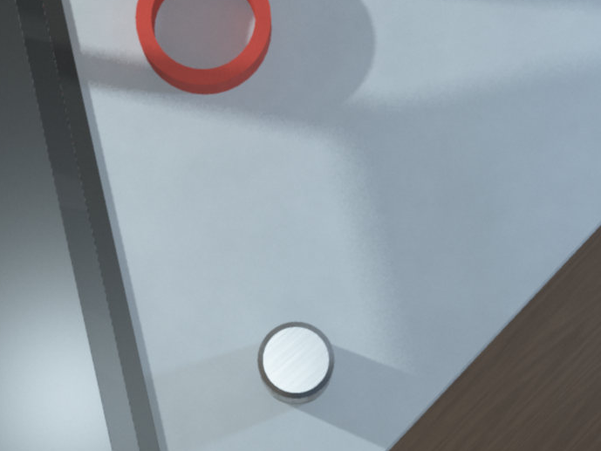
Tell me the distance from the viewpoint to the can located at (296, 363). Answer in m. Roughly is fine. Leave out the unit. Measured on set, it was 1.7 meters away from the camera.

1.7

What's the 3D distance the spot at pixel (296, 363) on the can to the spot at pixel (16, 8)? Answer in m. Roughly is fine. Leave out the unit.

0.4

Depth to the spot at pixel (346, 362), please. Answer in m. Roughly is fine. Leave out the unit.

1.8

